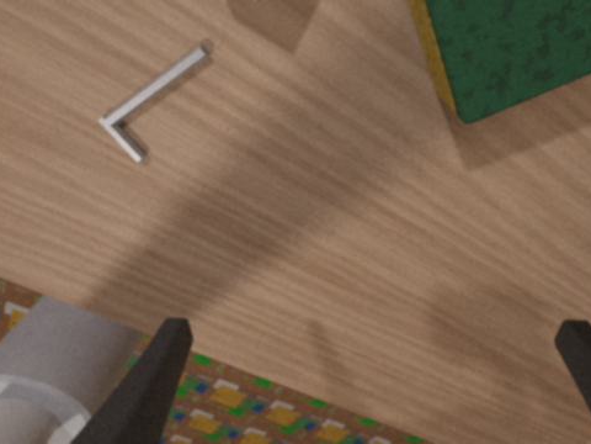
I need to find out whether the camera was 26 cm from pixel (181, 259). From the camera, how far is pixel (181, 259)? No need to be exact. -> Somewhere near 21 cm.
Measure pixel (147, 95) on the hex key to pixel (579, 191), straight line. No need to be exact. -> Just about 20 cm.
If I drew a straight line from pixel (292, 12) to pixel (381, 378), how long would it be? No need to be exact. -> I'd say 23 cm.
